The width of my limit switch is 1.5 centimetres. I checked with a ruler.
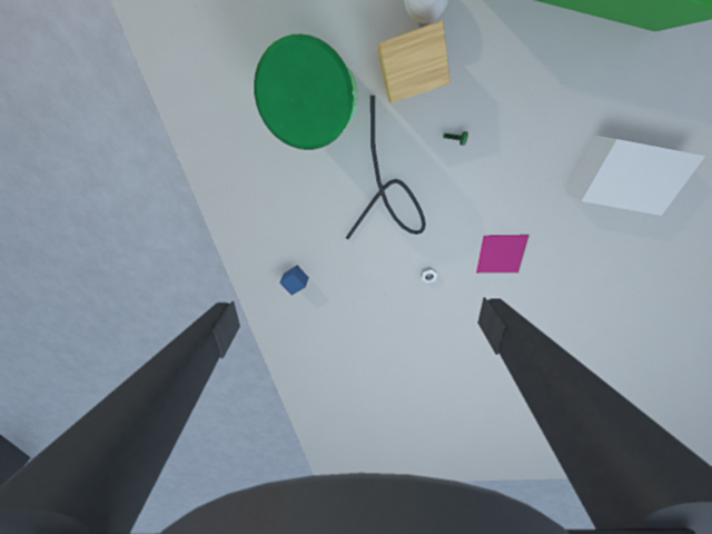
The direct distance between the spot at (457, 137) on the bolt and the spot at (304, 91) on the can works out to 17.9 centimetres.
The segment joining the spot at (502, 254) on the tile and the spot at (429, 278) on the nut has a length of 9.9 centimetres.
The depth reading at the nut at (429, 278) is 40.9 centimetres.
